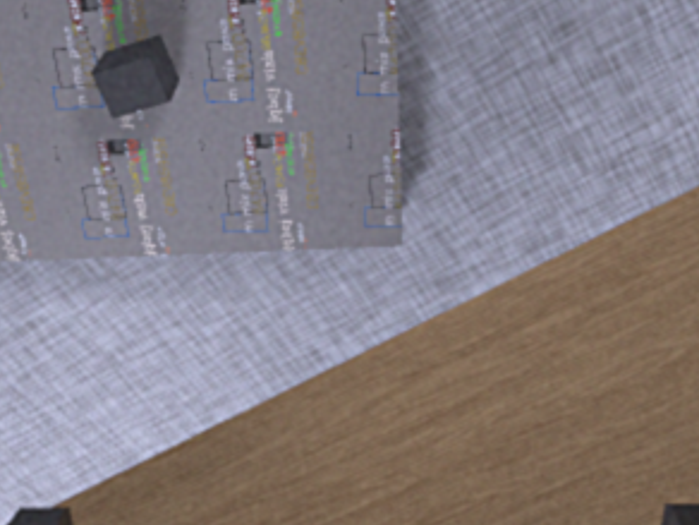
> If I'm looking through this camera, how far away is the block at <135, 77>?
around 0.37 m
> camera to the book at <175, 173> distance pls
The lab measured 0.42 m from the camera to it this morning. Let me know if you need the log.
0.42 m
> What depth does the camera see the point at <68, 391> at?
around 0.52 m
